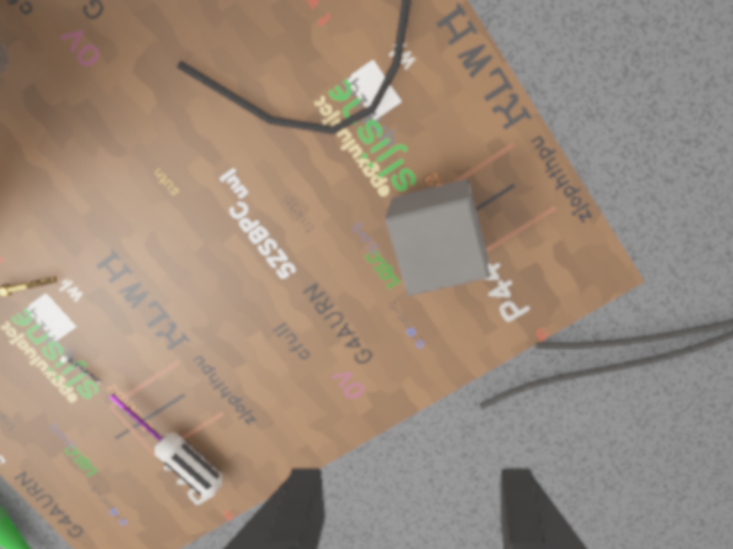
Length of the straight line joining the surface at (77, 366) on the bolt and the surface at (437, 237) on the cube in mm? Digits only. 232
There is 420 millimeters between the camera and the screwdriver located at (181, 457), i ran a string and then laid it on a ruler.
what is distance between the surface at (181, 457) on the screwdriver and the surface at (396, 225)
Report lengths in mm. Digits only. 200
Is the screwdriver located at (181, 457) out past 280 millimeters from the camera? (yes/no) Yes
